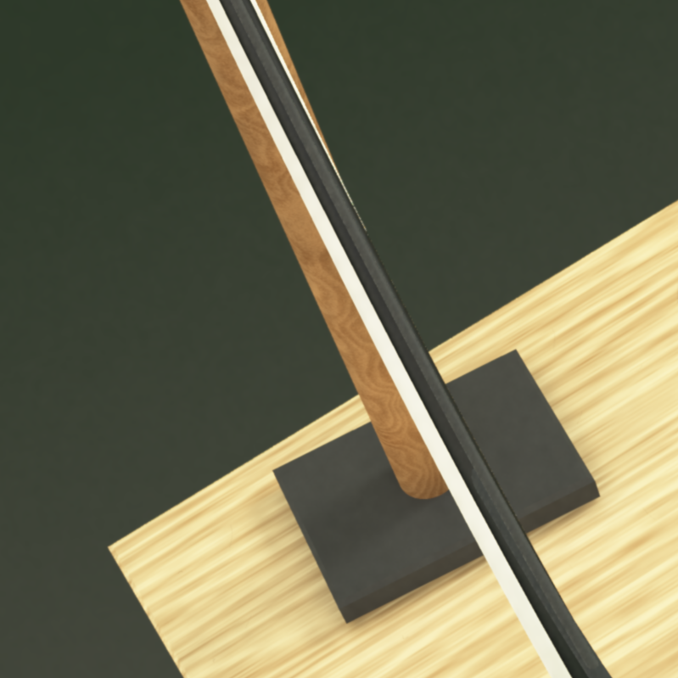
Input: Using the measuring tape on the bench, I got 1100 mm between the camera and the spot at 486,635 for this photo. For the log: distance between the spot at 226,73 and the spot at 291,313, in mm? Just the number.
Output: 1590
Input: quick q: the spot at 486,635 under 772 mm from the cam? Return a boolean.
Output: False
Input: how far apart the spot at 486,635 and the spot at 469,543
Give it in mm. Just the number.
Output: 43
